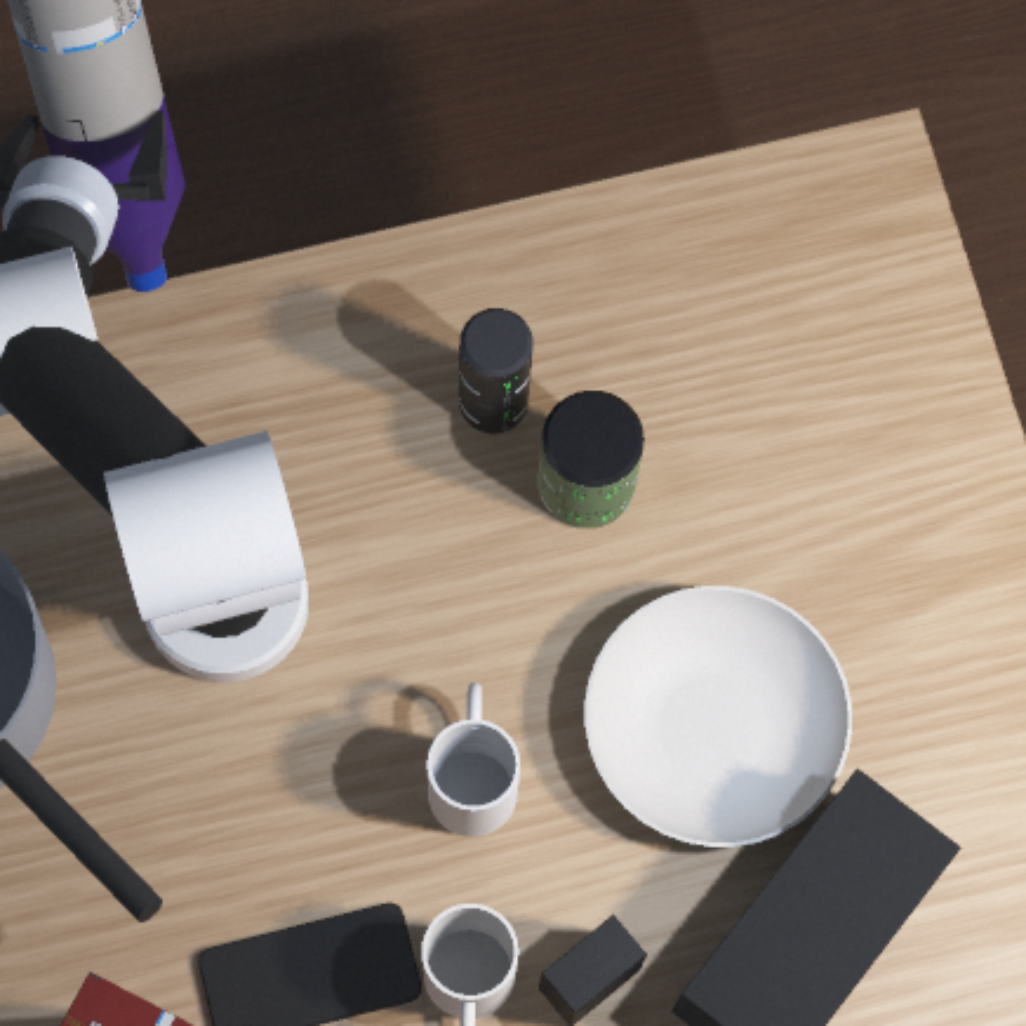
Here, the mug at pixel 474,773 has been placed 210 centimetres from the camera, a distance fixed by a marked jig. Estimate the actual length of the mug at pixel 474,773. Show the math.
Distance: about 210.0 cm (from the question)
Edge pixels: (474, 683), (474, 836)
Apparent span = 836 - 683 = 153 px
Focal length: about 2900 px
True span = distance * apparent span / focal length = 210.0 * 153 / 2900 = 11.1 cm
